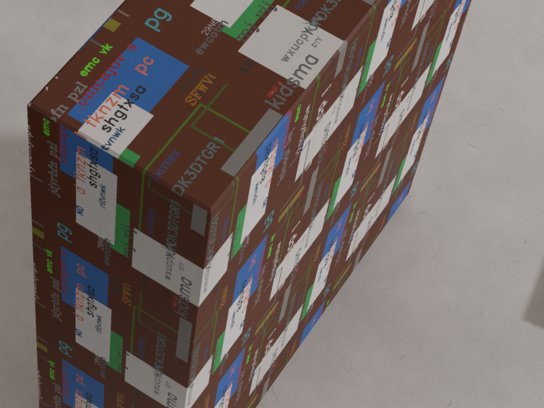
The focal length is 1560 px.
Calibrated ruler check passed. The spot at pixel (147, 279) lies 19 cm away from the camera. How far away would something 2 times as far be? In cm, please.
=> 38
